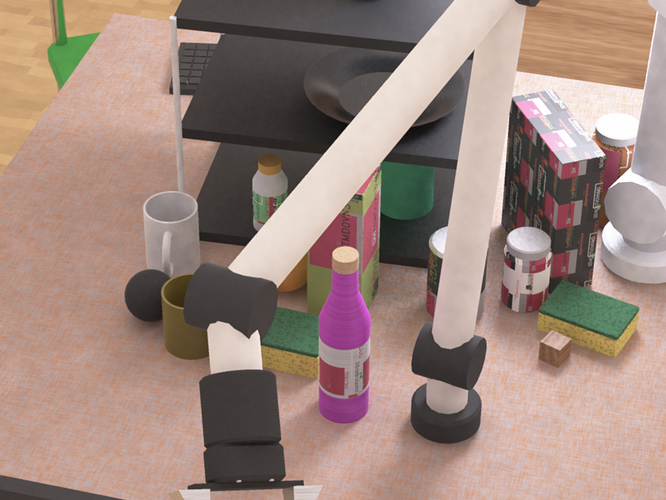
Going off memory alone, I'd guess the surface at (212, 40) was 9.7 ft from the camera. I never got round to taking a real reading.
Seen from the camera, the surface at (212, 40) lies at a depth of 9.8 ft.
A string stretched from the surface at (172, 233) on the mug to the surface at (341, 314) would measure 1.2 ft.
